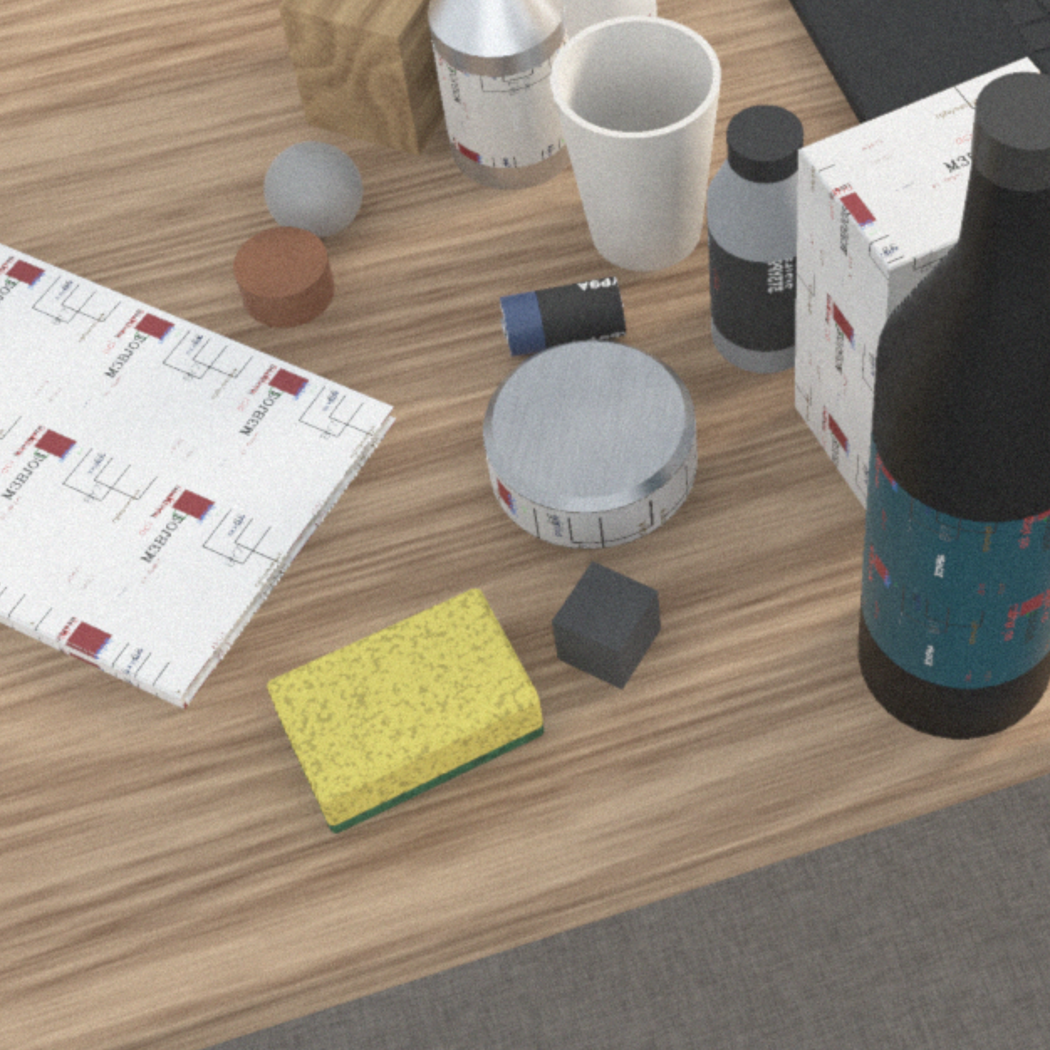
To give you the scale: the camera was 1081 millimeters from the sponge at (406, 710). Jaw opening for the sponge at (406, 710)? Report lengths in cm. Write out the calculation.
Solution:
Depth: about 108.1 cm, as given
Edge pixels: (373, 635), (443, 782)
Apparent size = sqrt((443 - 373)^2 + (782 - 635)^2) = 163 px
Focal length: about 2150 px
Physical size = depth * apparent size / focal length = 108.1 * 163 / 2150 = 8.2 cm
